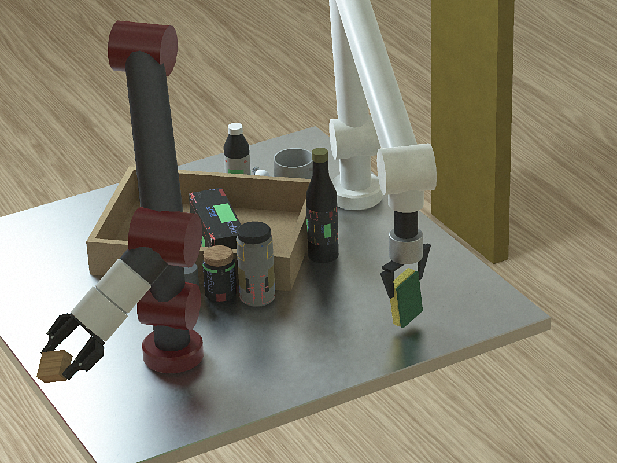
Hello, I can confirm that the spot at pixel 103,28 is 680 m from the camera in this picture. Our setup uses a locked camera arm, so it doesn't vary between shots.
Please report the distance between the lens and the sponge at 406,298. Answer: 353 centimeters
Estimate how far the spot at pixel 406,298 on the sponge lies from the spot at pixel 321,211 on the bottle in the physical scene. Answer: 29 centimeters
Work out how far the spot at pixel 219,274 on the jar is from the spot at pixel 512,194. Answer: 224 centimeters
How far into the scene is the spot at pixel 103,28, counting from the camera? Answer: That 680 m doesn't fit this picture. I'd estimate 682 centimeters.
